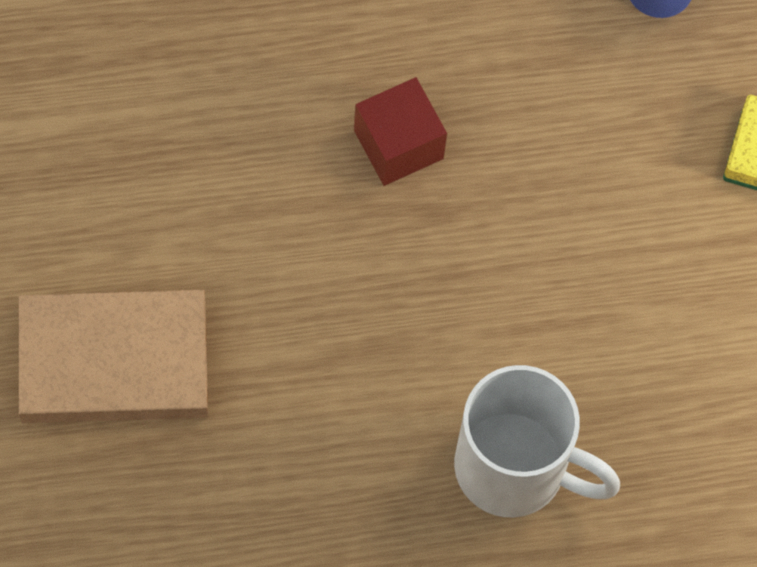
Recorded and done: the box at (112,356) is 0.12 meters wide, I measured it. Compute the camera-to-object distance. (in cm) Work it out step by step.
True size = 12.0 cm (your figure)
Edge pixels: (110, 293), (114, 420)
Size in pixels = √((114 − 110)² + (420 − 293)²) = 127 px
Focal length ≈ 2780 px
Depth = focal length × true size / size in pixels = 2780 × 12.0 / 127 = 262.7 cm
